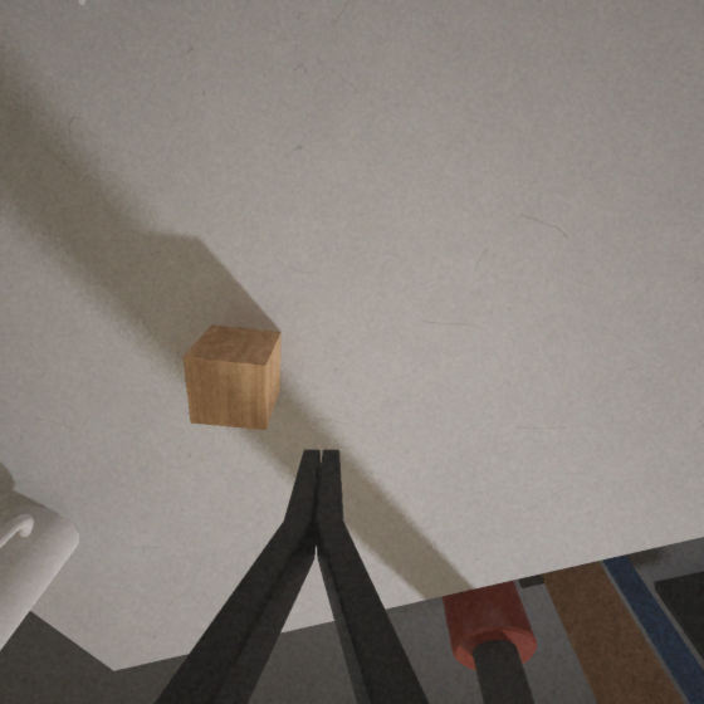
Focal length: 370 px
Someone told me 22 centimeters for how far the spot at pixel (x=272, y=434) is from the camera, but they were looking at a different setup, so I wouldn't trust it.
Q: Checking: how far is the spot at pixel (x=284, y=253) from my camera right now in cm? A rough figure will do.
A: Depth: 23 centimeters.
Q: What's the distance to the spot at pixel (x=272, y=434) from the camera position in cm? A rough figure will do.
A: Close to 30 centimeters.
